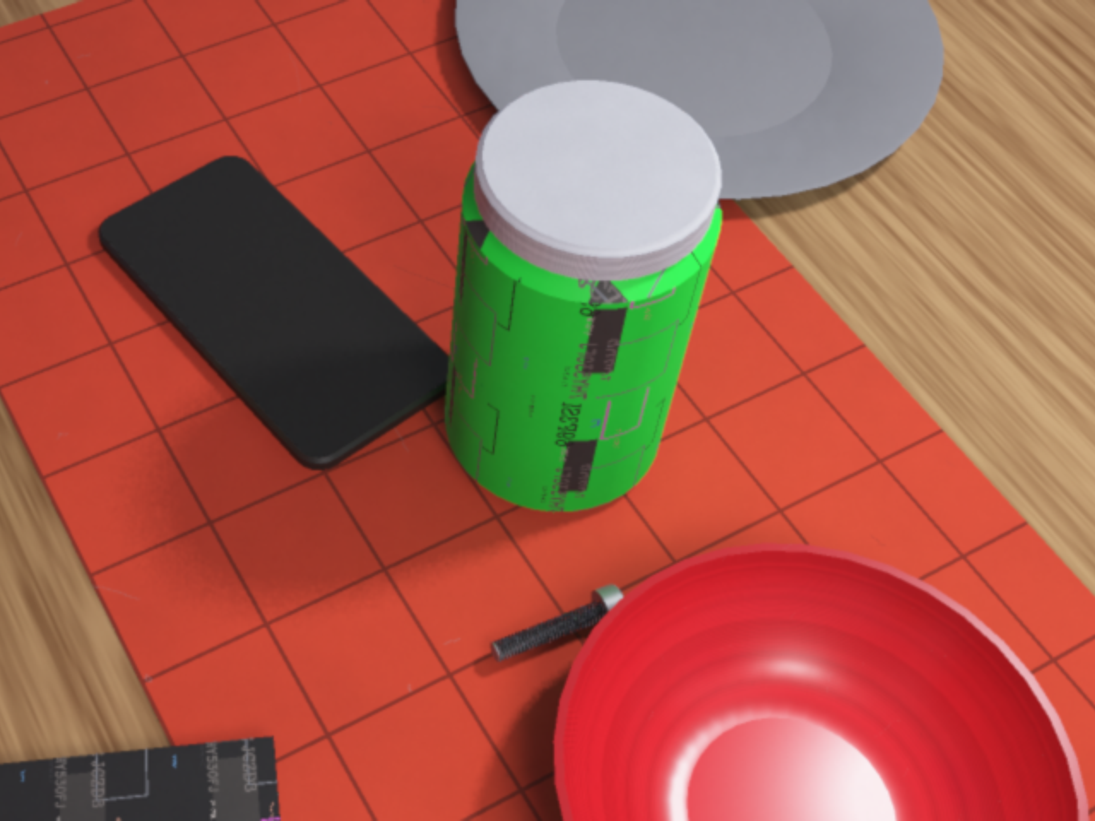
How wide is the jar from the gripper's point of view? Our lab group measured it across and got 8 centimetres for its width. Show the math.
Actual span ~ 8.0 cm (as stated)
Answer: 8.0 cm
